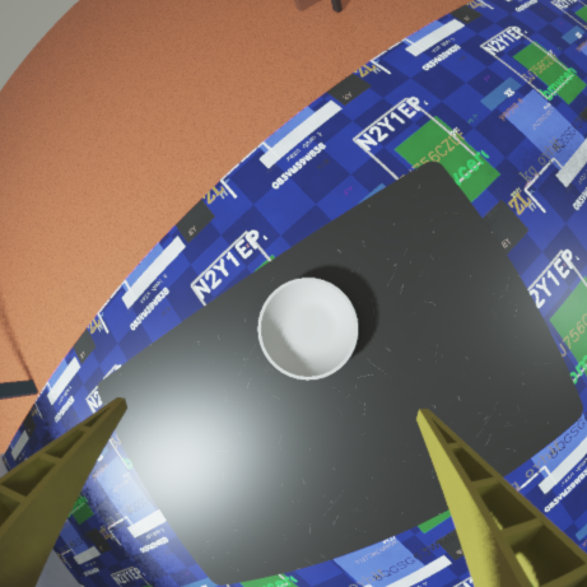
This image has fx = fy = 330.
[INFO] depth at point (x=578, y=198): 28.4 centimeters
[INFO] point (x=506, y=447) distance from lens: 28.5 centimeters
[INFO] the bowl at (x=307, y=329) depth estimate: 34.8 centimeters
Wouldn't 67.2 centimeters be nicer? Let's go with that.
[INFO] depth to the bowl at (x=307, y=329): 34.8 centimeters
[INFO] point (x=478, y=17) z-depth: 32.9 centimeters
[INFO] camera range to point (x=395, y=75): 35.4 centimeters
